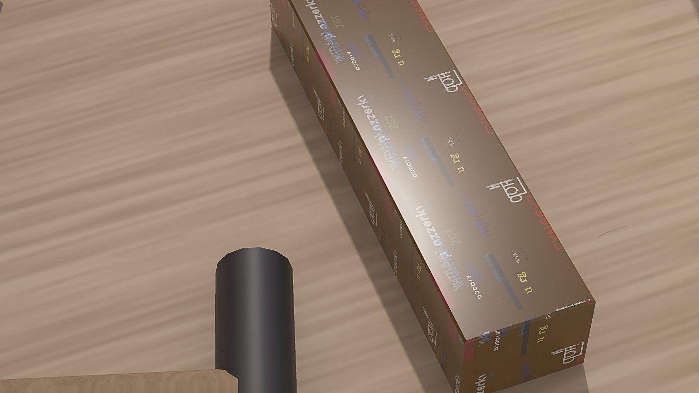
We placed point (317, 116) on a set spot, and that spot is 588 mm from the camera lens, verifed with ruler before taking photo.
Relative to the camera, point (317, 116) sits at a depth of 588 mm.
